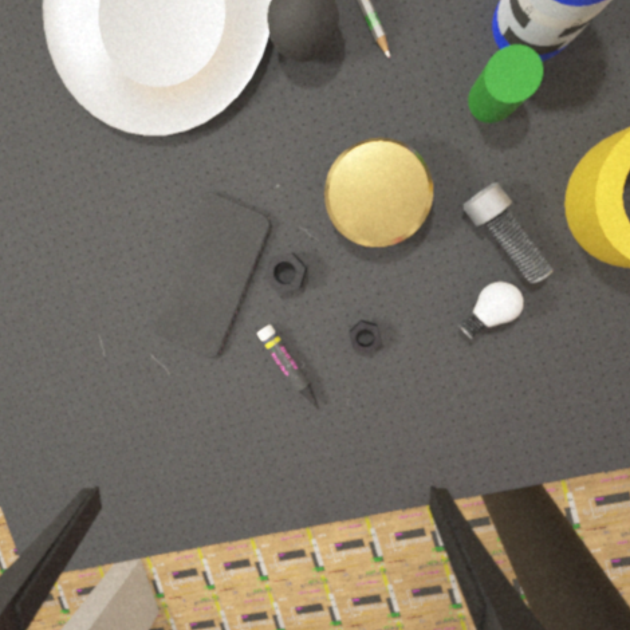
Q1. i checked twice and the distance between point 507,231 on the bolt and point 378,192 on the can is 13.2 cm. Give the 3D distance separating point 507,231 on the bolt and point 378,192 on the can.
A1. 13.2 cm

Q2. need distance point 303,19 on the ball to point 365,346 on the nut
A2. 32.3 cm

